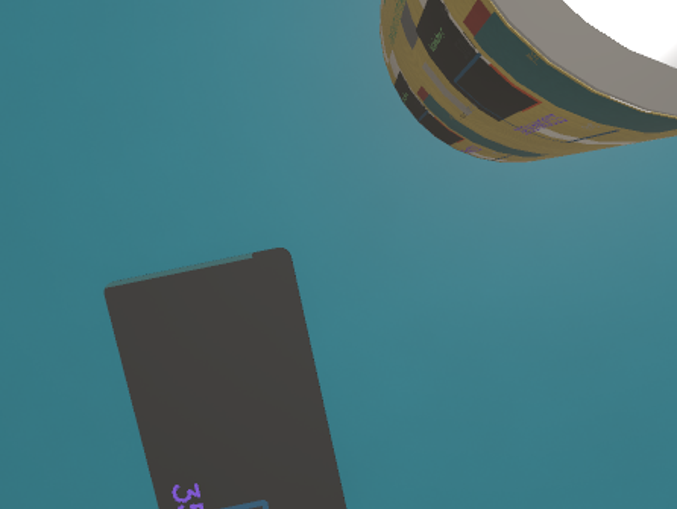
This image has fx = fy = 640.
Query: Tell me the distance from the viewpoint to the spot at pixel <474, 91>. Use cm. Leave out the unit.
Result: 10.7
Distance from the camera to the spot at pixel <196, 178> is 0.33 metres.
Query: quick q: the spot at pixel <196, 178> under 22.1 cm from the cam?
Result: nope
